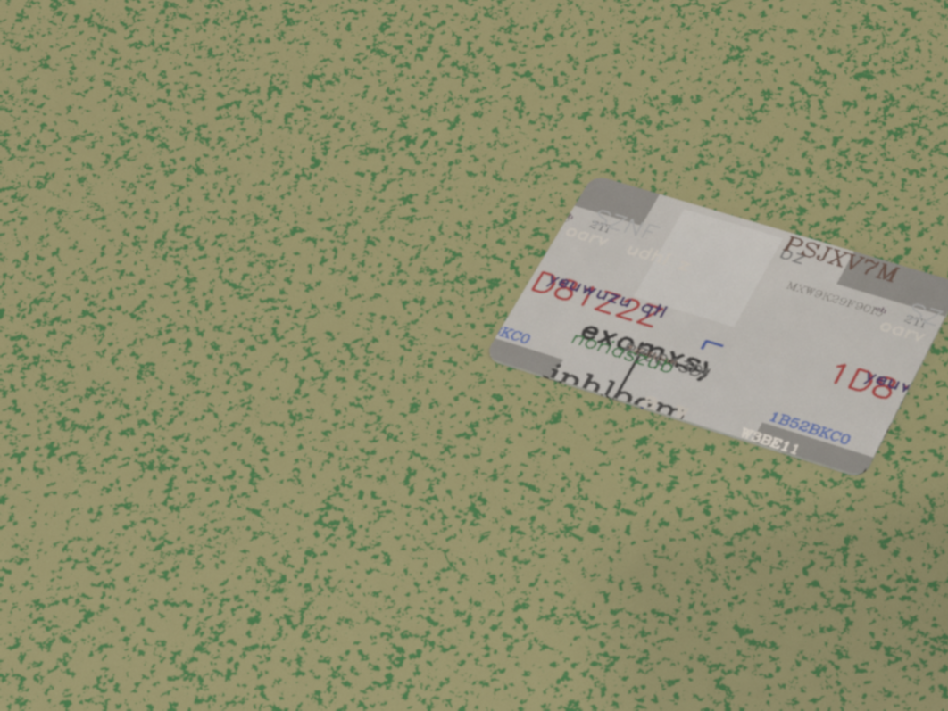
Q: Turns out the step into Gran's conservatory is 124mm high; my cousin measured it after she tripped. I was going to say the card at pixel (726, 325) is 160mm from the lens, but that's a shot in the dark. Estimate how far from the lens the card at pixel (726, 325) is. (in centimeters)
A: 75 centimeters.
